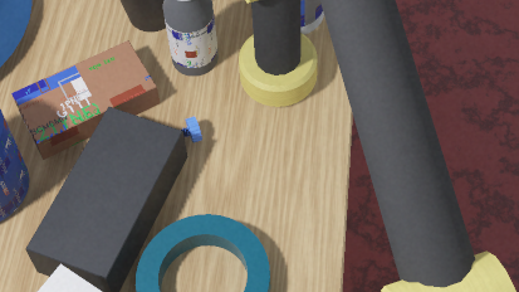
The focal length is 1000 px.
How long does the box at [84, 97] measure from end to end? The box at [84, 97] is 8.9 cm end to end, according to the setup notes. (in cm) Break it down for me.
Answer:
Physical span = 8.9 cm (your figure)
No estimate is needed, so the answer is 8.9 cm.
